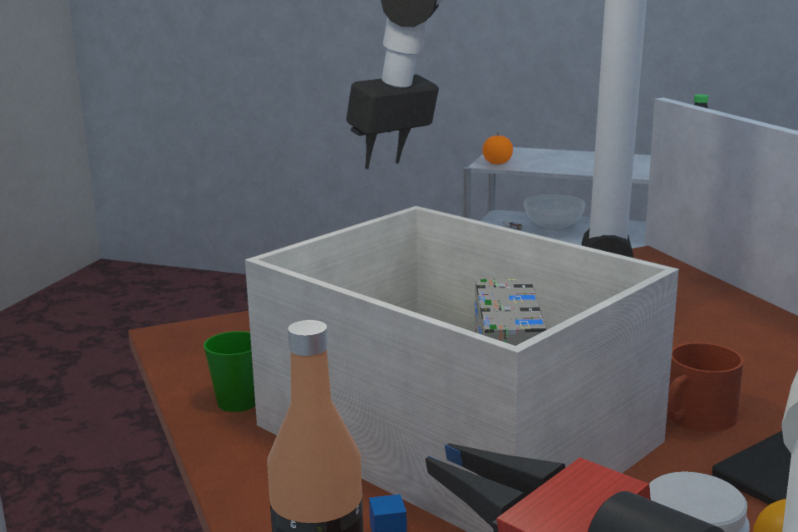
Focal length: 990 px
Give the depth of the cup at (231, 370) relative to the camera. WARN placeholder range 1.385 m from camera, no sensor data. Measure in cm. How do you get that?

Physical span: about 10.5 cm
Edges: (226, 332), (232, 411)
Span in the image = sqrt((232 - 226)^2 + (411 - 332)^2) = 79 px
Depth = focal length * physical span / span in the image = 990 * 10.5 / 79 = 131.6 cm
